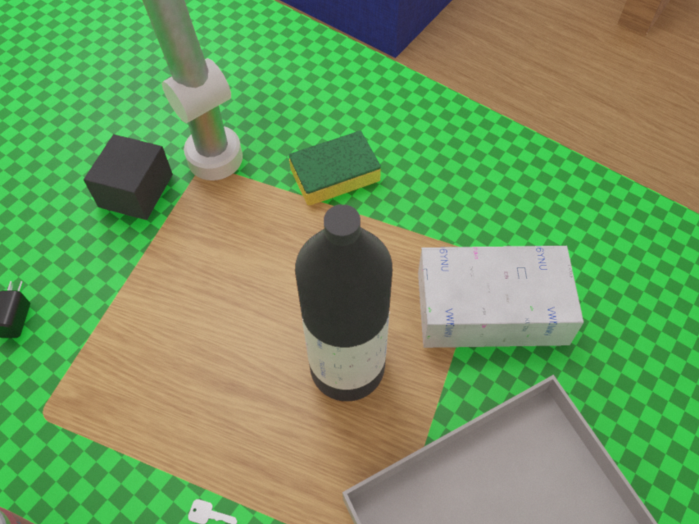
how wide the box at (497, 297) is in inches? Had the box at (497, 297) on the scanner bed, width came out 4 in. 4
